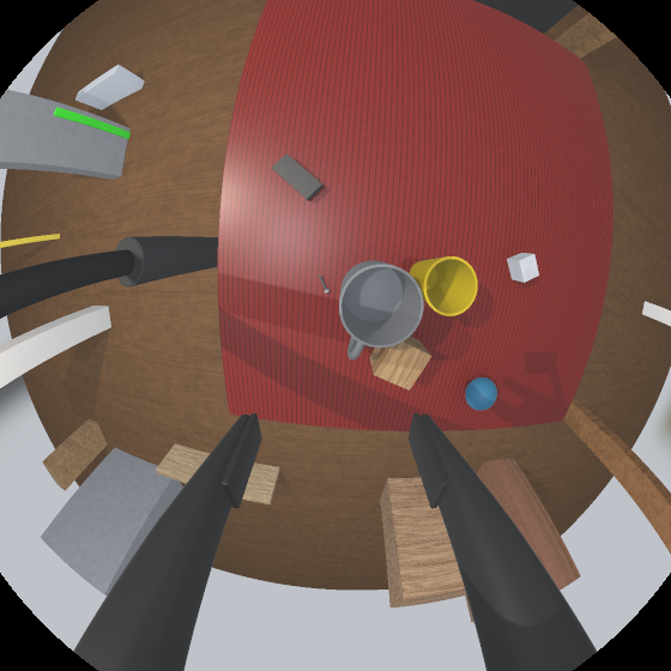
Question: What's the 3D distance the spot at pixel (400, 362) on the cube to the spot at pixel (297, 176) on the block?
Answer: about 28.5 centimeters

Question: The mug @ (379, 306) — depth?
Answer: about 36 centimeters

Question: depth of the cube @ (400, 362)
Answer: about 32.8 centimeters

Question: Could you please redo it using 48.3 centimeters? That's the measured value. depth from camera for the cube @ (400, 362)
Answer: 48.3 centimeters

